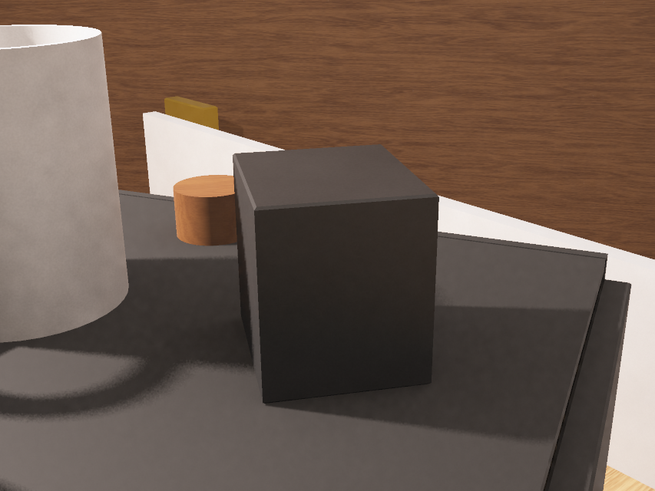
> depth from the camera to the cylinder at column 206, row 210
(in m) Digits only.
0.367
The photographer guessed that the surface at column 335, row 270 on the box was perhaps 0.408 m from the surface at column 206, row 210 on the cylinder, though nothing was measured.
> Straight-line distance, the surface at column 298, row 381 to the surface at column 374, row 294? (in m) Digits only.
0.035
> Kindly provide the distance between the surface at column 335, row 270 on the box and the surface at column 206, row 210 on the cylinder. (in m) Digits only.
0.145
